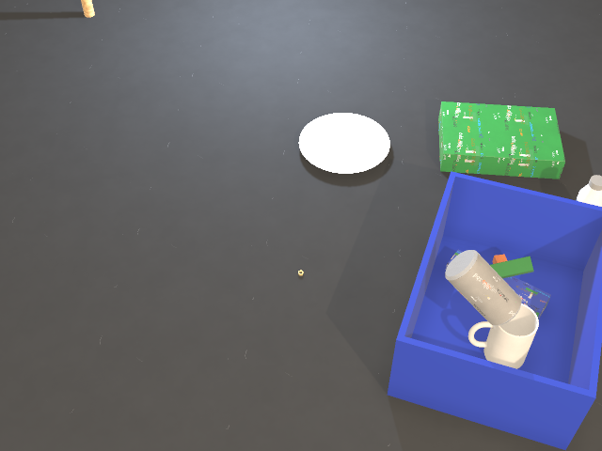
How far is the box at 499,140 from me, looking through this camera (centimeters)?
164.3 cm
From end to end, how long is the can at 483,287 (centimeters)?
13.4 cm
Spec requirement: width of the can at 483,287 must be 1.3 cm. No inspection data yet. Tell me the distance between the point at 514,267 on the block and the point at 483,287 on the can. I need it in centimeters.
21 cm
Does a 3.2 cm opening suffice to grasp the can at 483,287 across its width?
no
